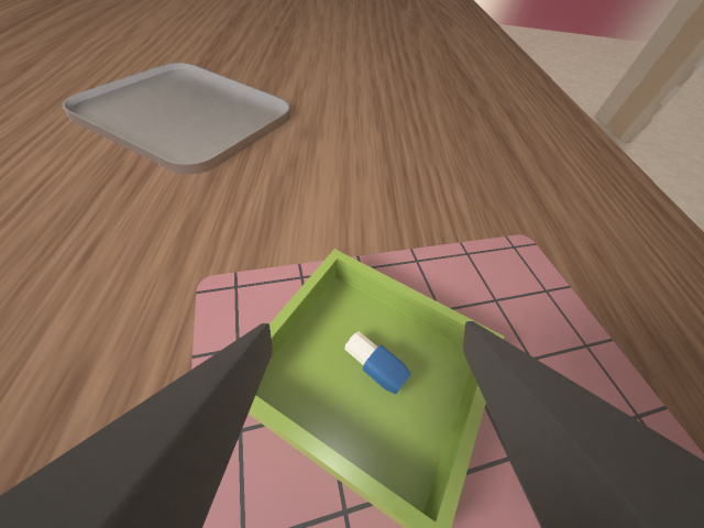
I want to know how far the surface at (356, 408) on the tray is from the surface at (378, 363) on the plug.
26mm
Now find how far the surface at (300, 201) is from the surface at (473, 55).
506mm
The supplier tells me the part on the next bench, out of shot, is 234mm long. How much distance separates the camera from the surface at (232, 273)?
212mm
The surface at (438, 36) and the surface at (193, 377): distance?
739mm
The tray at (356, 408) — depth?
164mm
